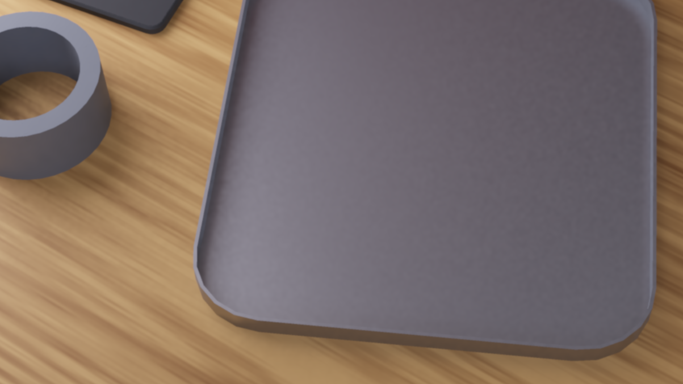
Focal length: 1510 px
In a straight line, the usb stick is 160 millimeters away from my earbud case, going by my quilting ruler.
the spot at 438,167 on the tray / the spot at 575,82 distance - 116 millimeters
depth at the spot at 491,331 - 909 millimeters
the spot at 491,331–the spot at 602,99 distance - 192 millimeters
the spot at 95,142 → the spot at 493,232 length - 266 millimeters
